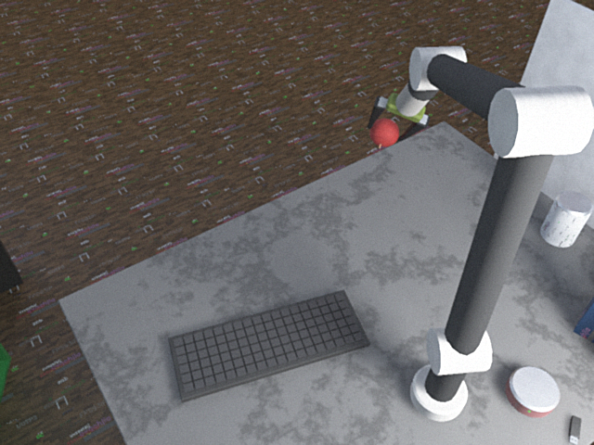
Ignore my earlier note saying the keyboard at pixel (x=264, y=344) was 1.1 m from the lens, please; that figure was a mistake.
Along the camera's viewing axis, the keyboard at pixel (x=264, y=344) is 1.032 m out.
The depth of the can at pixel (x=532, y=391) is 0.959 m.
